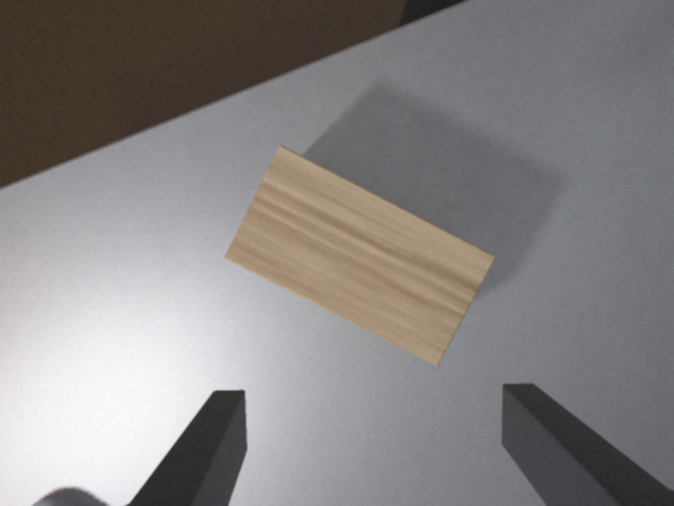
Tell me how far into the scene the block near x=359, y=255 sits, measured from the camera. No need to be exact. 23 centimetres
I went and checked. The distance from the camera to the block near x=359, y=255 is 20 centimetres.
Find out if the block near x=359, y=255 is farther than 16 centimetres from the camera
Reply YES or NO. YES
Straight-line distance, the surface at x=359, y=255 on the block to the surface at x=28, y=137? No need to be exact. 108 centimetres
